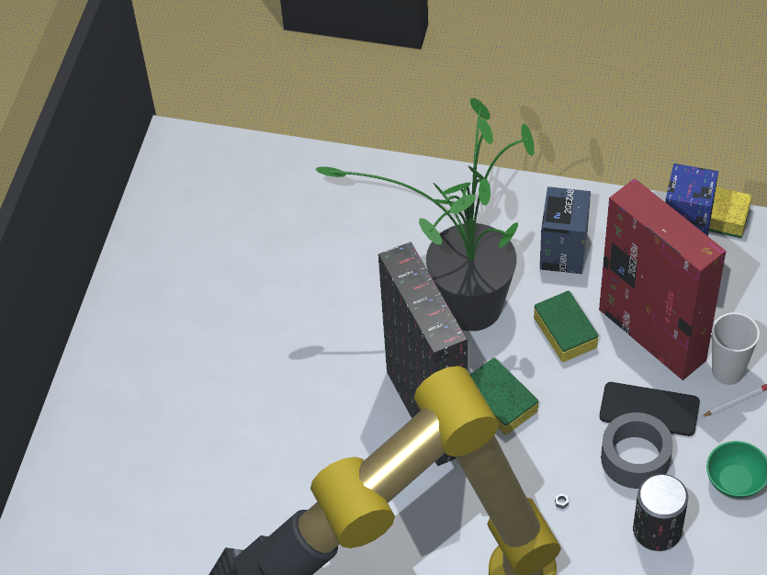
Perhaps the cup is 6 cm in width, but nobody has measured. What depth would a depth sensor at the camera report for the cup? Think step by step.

Real size ≈ 6.4 cm
Endpoints: (712, 348), (754, 348)
Size in the image = 754 - 712 = 42 px
Focal length ≈ 1920 px
Depth = focal length × real size / size in the image = 1920 × 6.4 / 42 = 292.6 cm
